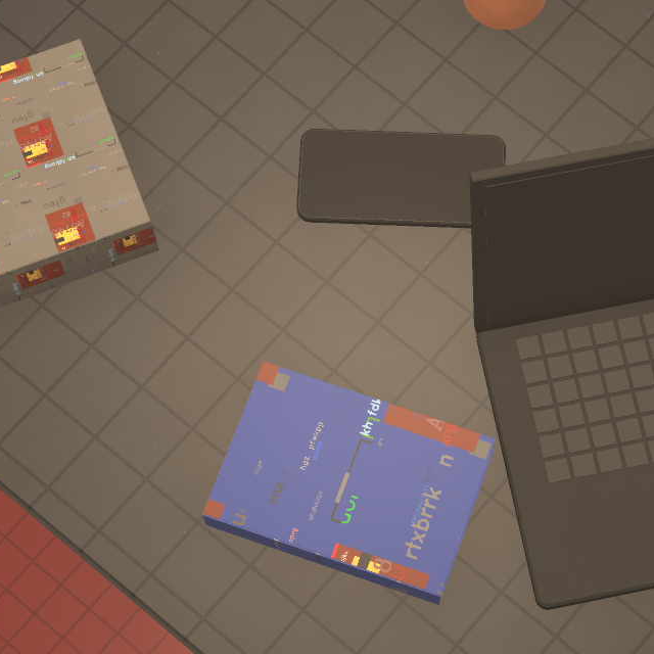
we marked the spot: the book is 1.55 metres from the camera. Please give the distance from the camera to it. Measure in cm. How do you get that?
Distance from the camera = 155.0 cm, as given
Answer: 155.0 cm
